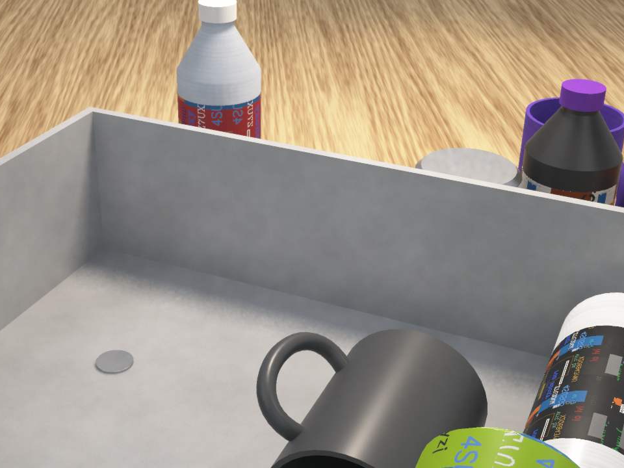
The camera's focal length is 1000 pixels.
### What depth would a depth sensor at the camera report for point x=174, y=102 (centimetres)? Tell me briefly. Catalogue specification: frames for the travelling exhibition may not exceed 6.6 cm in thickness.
109.6 cm.

